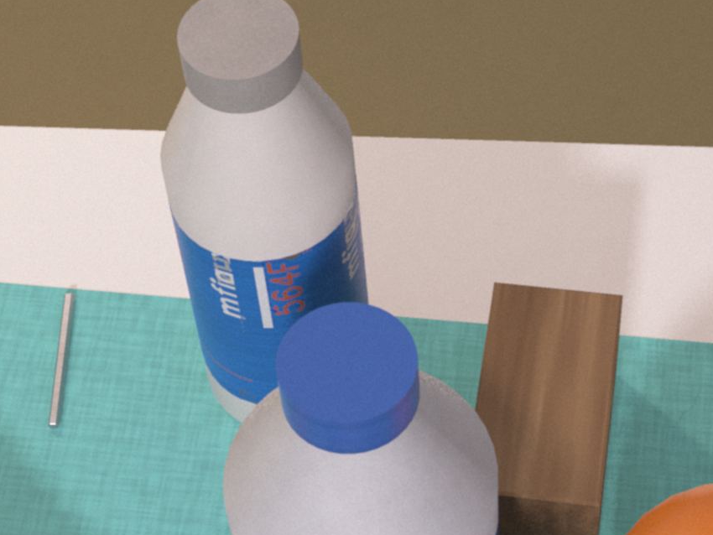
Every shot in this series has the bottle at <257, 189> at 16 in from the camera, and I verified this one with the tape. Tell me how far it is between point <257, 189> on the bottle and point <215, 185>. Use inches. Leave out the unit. 0.3
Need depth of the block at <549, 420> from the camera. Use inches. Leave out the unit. 17.2
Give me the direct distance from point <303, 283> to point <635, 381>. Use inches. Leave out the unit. 3.8
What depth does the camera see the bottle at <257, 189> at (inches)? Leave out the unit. 16
